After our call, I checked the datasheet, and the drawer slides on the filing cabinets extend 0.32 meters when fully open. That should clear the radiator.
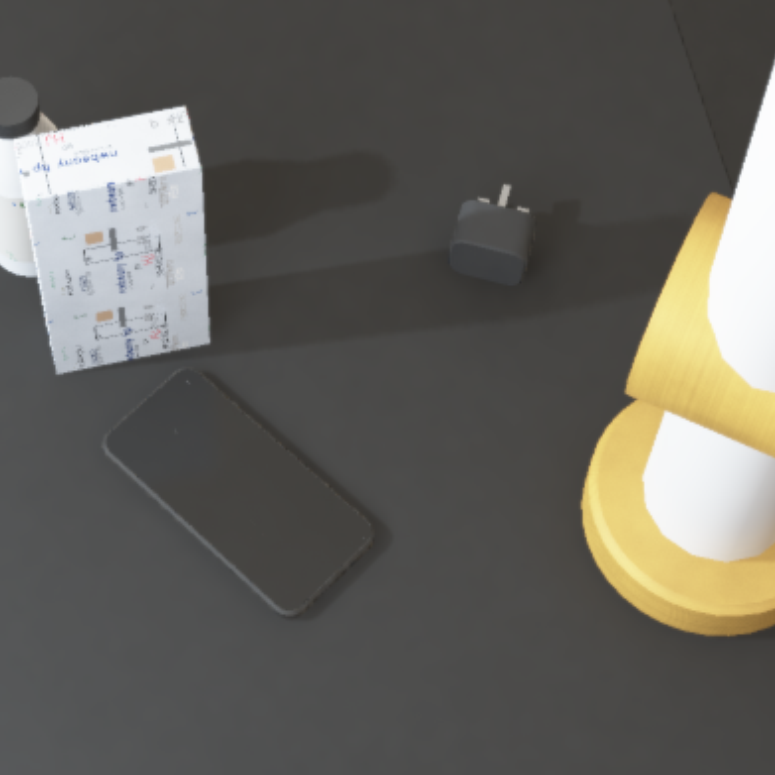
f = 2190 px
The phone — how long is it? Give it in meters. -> 0.141m
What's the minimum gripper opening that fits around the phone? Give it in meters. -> 0.068m
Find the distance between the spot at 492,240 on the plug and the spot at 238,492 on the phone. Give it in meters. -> 0.193m
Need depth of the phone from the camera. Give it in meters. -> 1.13m
